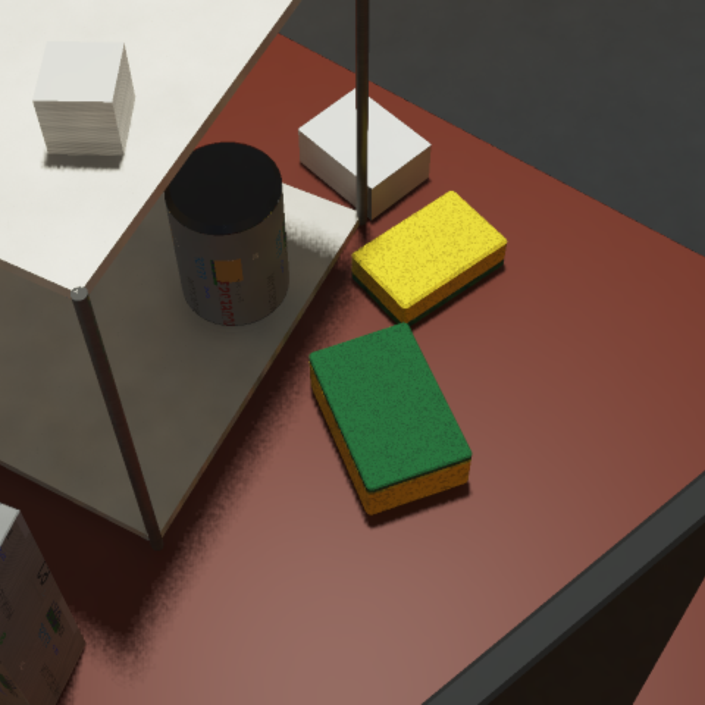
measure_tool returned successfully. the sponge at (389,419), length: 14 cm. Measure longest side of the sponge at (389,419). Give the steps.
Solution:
True size ≈ 14.0 cm (from the question)
There's nothing to calculate: the length is 14.0 cm.
